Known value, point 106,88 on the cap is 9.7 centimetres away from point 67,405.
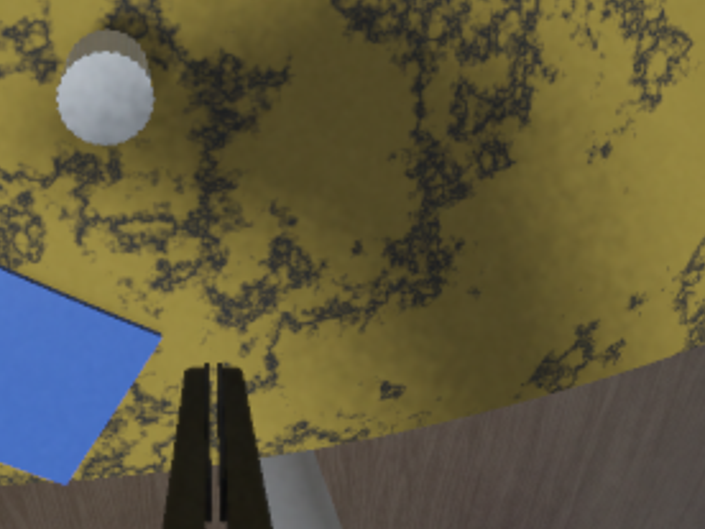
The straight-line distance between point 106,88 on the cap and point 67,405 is 9.7 centimetres.
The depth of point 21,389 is 16.8 centimetres.
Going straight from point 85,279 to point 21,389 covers 3.8 centimetres.
